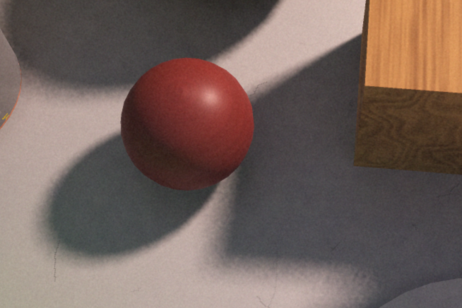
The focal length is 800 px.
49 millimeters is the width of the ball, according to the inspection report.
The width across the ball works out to 49 millimeters.
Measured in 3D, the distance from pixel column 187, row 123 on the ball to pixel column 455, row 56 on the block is 97 millimeters.
